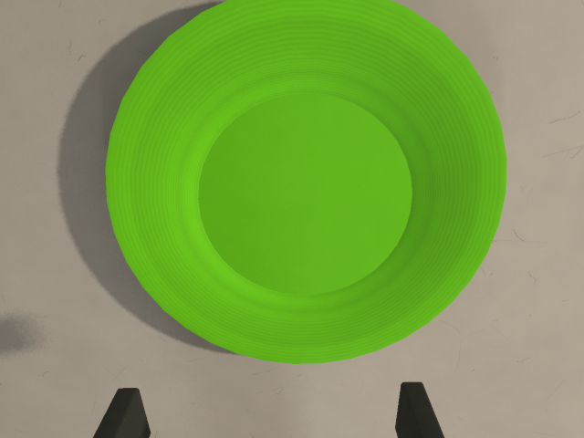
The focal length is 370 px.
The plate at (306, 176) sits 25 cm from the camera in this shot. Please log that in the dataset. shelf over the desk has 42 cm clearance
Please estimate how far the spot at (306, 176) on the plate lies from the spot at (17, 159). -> 19.7 cm
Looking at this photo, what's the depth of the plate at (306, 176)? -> 25 cm
